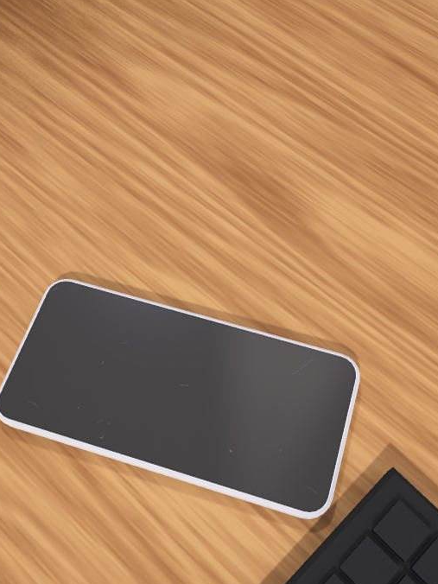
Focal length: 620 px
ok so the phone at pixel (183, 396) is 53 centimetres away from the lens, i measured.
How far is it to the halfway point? 26.5 centimetres.
